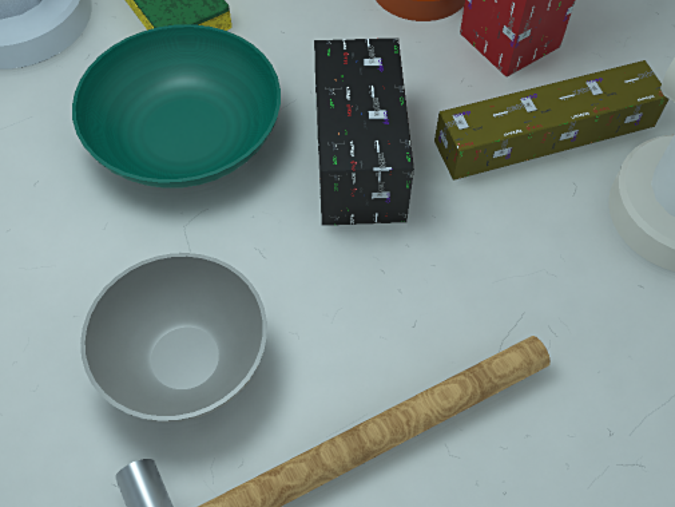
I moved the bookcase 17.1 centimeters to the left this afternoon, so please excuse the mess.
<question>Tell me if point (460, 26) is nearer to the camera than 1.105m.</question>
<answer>Yes</answer>
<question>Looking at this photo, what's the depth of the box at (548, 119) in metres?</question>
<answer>Roughly 0.656m</answer>
